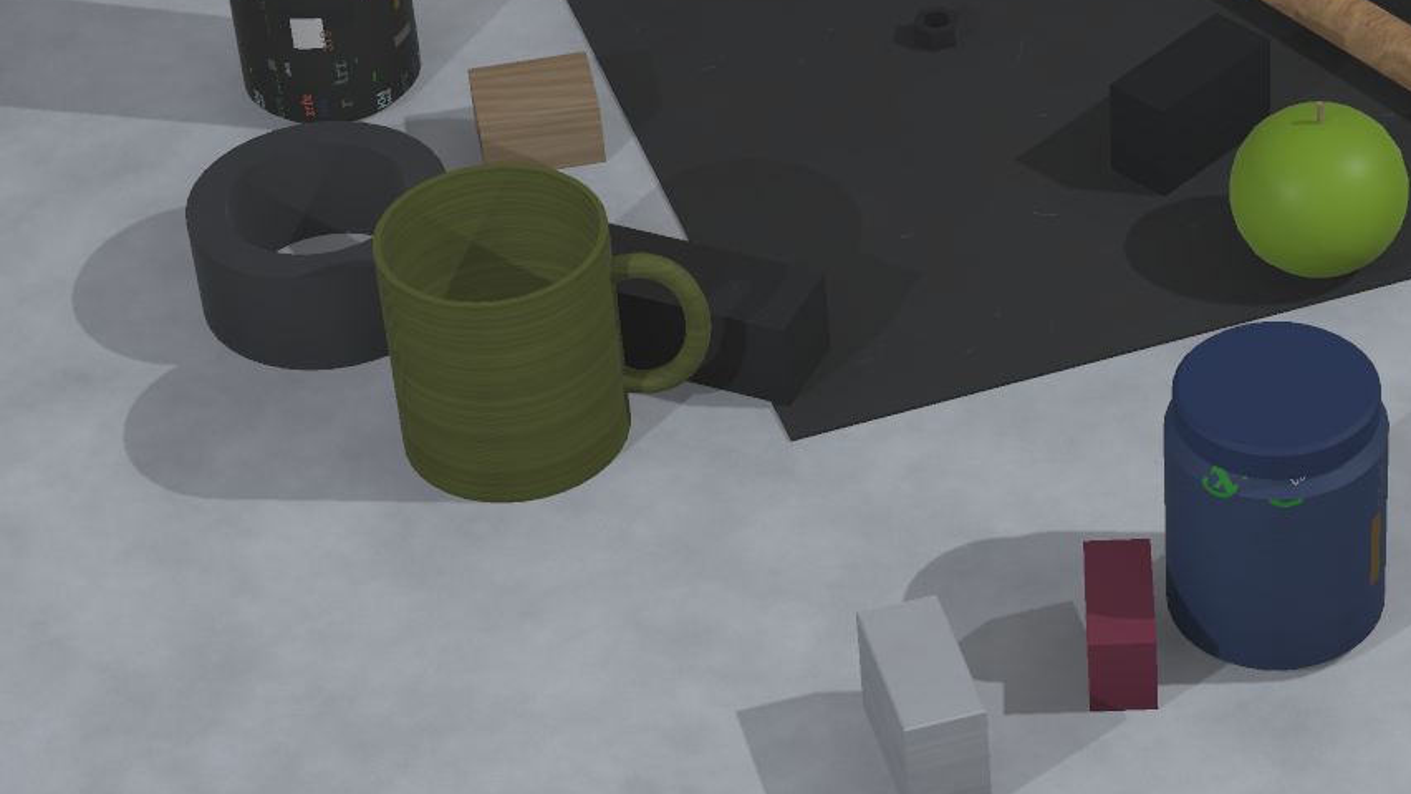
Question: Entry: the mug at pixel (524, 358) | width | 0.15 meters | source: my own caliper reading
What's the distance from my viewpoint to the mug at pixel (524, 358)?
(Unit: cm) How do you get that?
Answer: True size = 15.0 cm, as given
Edges: (390, 351), (704, 301)
Apparent size = √((704 − 390)² + (351 − 301)²) = 318 px
Focal length ≈ 4340 px
Depth = focal length × true size ÷ apparent size = 4340 × 15.0 ÷ 318 = 204.7 cm
